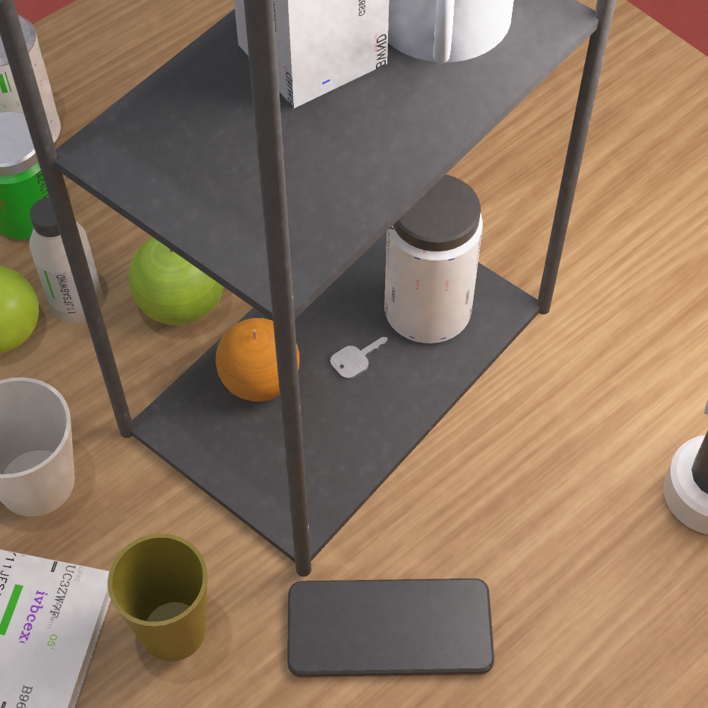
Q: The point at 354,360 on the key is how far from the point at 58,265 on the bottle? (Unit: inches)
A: 9.8 in
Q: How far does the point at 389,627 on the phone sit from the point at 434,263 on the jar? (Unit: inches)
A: 10.6 in
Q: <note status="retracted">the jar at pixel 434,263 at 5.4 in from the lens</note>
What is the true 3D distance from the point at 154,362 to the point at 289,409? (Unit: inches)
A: 13.1 in
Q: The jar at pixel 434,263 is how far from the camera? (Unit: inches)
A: 38.7 in
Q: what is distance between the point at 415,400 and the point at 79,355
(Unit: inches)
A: 11.1 in
